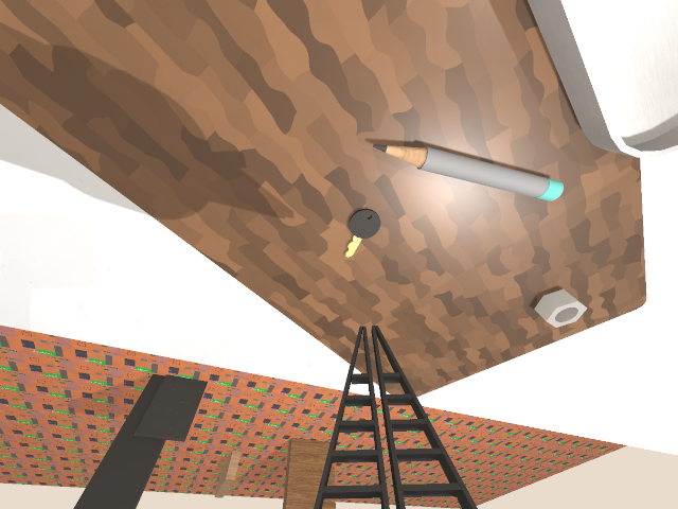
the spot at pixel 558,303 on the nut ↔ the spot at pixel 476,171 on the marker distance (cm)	17.4
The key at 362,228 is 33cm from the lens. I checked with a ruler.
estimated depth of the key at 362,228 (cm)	33
